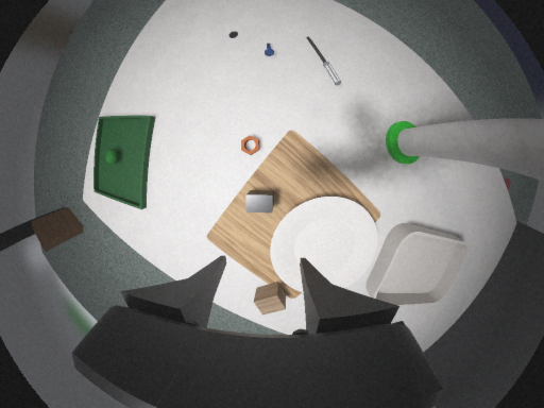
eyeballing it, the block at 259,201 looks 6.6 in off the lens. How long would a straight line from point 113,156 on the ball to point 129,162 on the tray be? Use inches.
Approximately 1.8 in

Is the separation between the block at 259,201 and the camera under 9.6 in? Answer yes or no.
No

